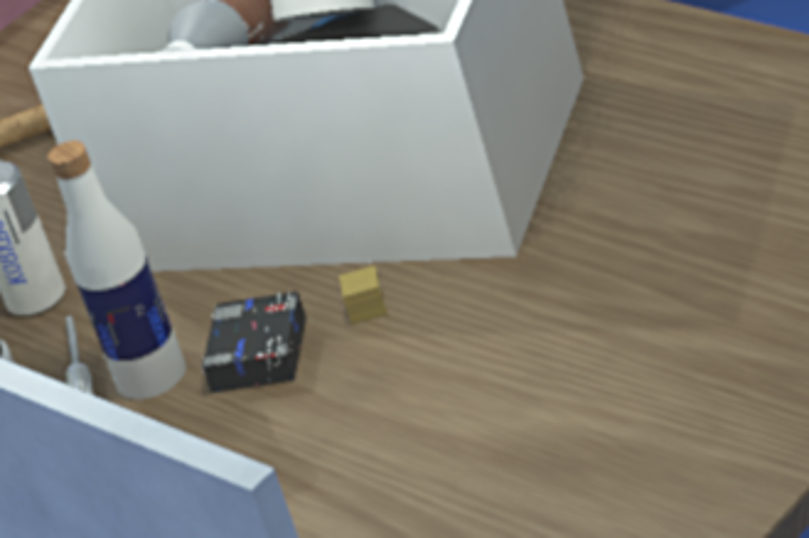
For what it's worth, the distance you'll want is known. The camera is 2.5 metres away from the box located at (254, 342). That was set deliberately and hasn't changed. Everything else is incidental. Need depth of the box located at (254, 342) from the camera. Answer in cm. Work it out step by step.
Depth ≈ 250.0 cm (as stated)
There's nothing to calculate: the depth is 250.0 cm.
